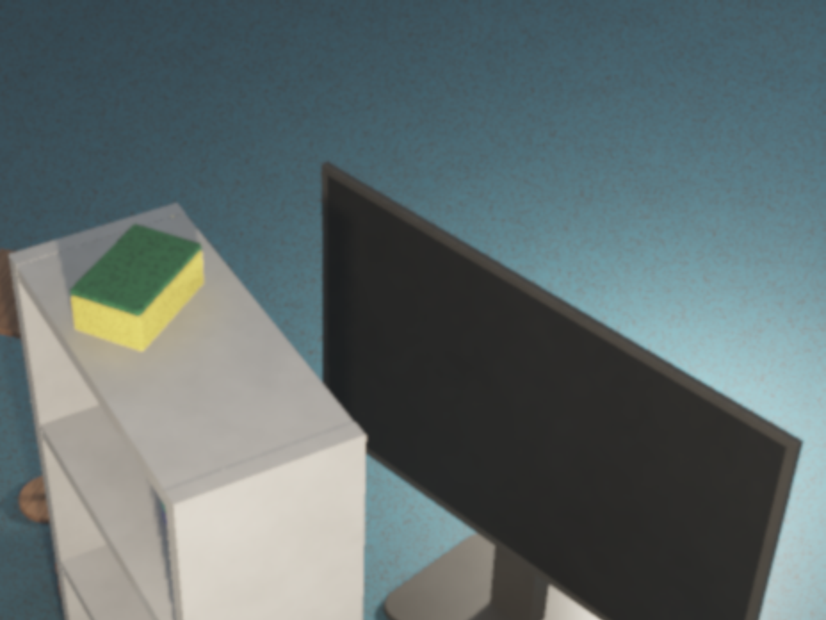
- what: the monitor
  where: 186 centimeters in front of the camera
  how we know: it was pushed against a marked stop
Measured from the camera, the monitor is 186 centimeters away.
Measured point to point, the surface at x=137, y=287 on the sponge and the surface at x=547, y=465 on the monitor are 56 centimeters apart.
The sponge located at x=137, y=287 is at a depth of 151 centimeters.
